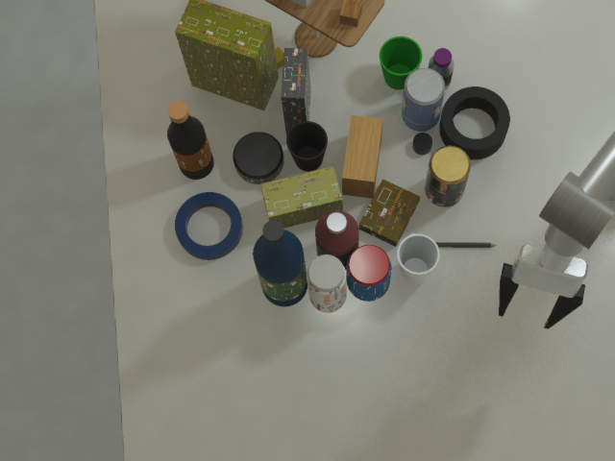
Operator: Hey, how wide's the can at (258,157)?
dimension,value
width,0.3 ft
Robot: The span of the can at (258,157) from edge to edge is 0.3 ft.
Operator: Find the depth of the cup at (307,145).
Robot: The range from the camera to the cup at (307,145) is 7.4 ft.
